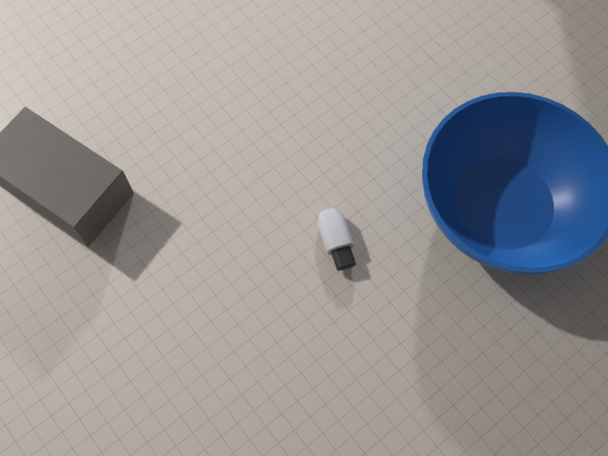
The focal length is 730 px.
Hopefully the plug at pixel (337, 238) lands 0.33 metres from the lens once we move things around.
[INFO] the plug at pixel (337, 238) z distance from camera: 0.448 metres
